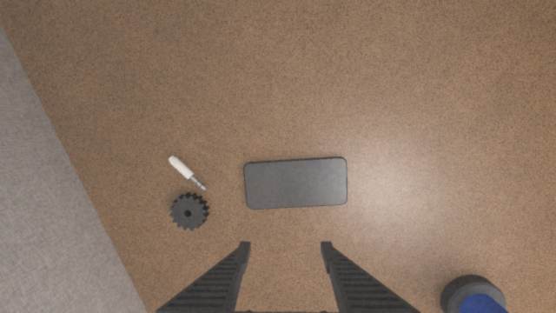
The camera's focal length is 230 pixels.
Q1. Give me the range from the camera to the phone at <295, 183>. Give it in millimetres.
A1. 339

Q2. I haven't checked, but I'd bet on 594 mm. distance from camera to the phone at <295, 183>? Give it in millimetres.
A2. 339

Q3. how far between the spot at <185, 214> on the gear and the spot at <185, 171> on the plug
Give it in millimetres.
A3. 66

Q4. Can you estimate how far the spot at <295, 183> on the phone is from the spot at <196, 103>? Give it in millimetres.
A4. 185

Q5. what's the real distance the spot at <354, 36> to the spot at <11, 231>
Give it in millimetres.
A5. 816

